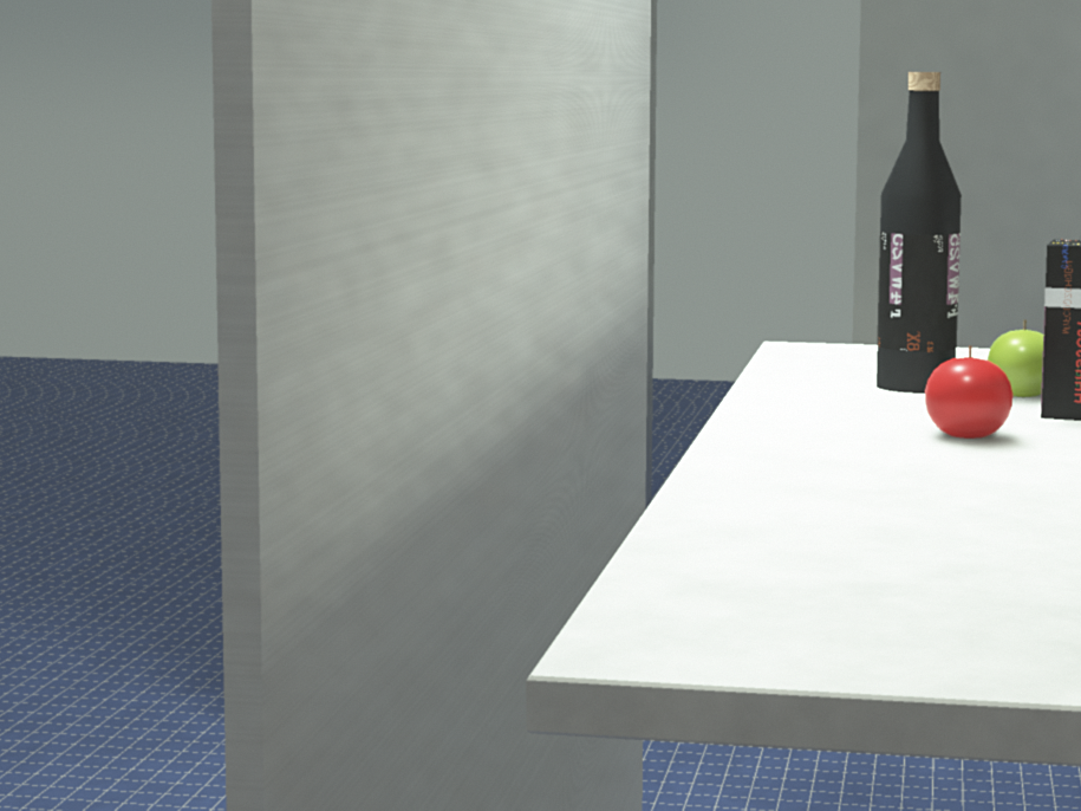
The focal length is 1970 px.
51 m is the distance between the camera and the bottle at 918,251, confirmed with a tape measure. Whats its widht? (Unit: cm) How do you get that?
51 m can't be right, so I'll go by the picture.
Depth ≈ 185.8 cm
Endpoints: (881, 231), (960, 233)
Apparent size = √((960 - 881)² + (233 - 231)²) = 79 px
Actual size = depth · apparent size / focal length = 185.8 · 79 / 1970 = 7.5 cm
